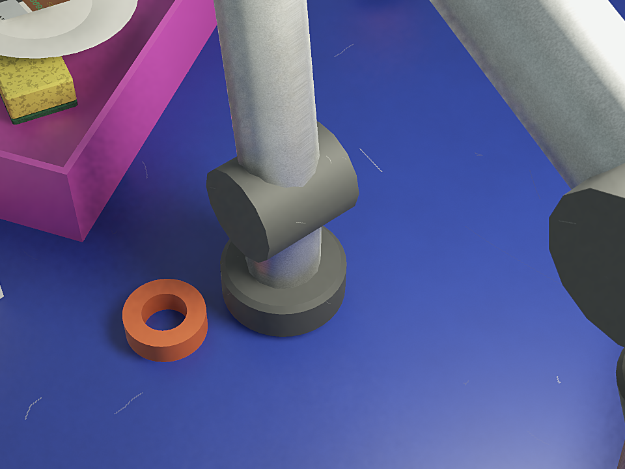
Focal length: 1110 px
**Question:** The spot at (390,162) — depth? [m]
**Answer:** 0.896 m.

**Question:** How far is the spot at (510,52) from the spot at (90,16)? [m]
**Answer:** 0.62 m.

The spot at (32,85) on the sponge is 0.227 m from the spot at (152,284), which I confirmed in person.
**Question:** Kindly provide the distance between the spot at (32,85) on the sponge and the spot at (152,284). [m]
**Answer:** 0.227 m.

